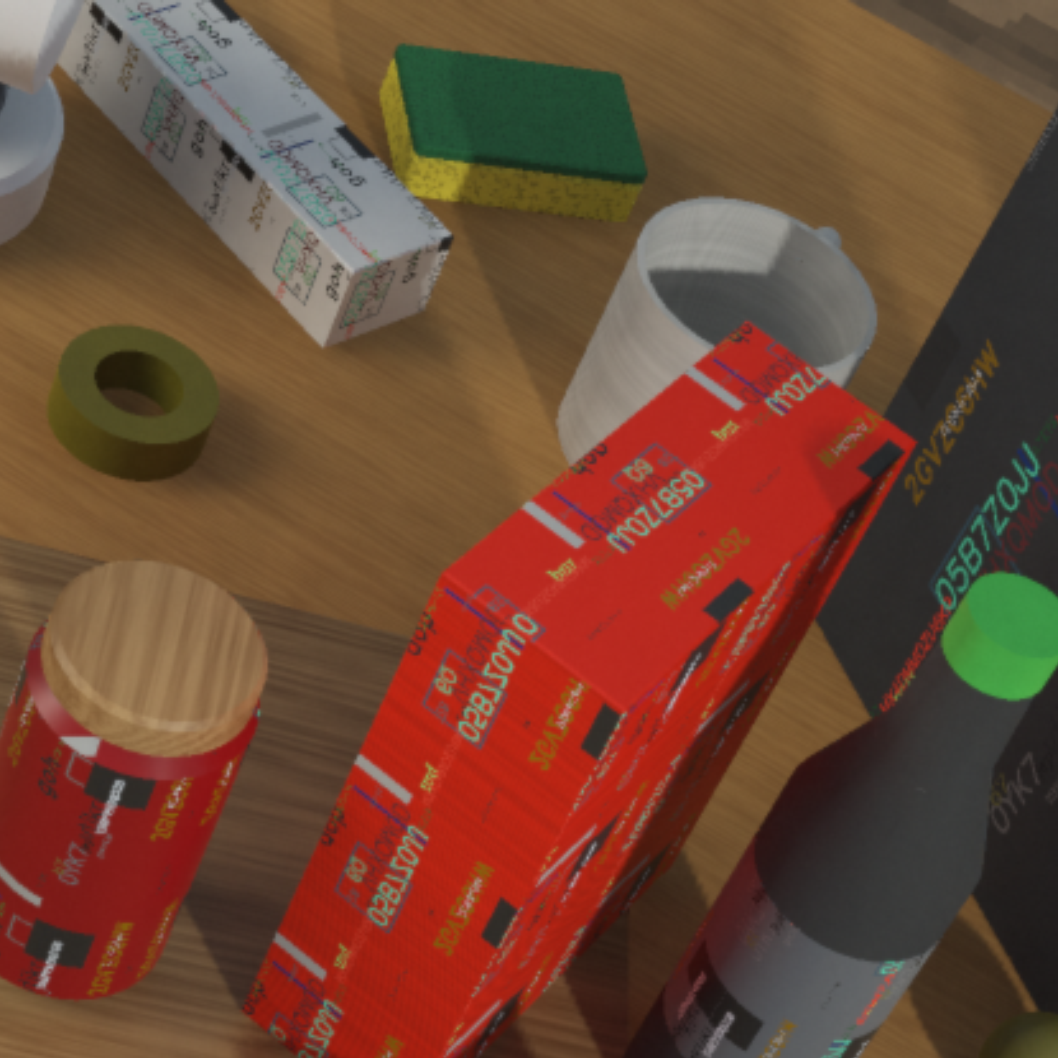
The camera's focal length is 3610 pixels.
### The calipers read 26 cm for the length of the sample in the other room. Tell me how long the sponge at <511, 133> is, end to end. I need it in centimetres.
9.9 cm

